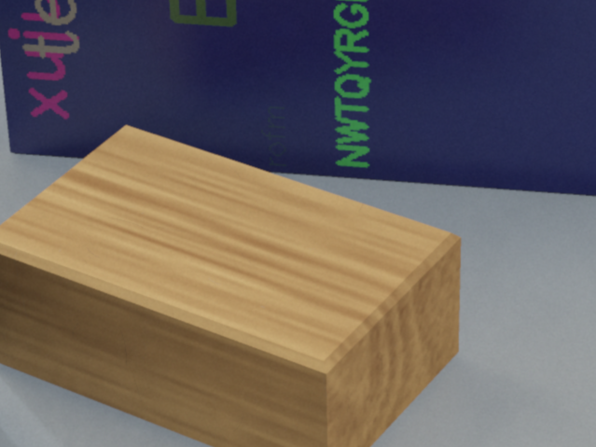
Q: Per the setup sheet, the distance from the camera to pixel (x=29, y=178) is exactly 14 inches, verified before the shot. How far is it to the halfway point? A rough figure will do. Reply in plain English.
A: Going by the figure you gave, it's 7 inches.
